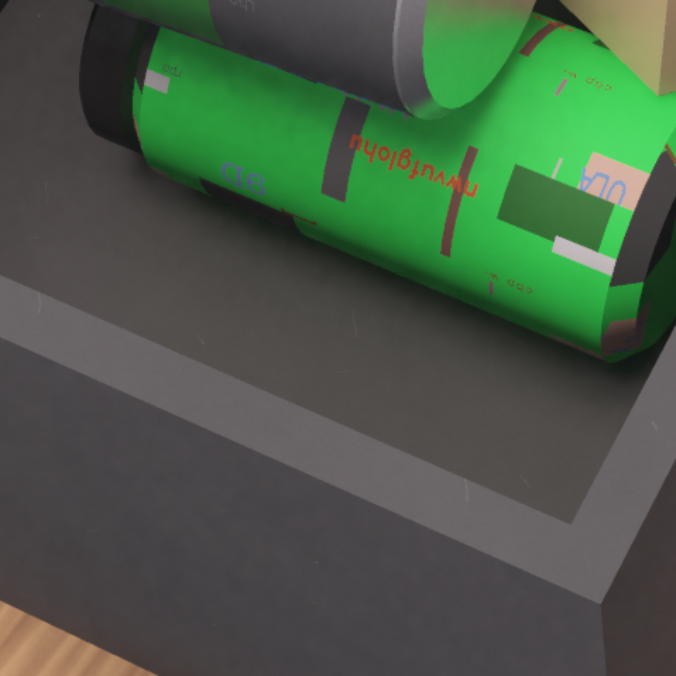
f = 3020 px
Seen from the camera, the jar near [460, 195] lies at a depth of 685mm.
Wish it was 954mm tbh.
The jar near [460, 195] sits 685mm from the camera.
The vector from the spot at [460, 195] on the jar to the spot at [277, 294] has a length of 78mm.
